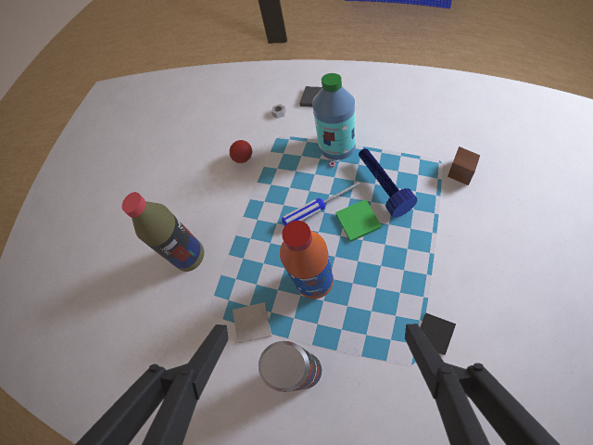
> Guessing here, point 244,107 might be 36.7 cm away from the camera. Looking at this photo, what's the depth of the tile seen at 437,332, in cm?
Looks like 41.2 cm.
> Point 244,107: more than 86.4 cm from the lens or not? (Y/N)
N
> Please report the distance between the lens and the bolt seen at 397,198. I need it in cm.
47.2 cm or so.
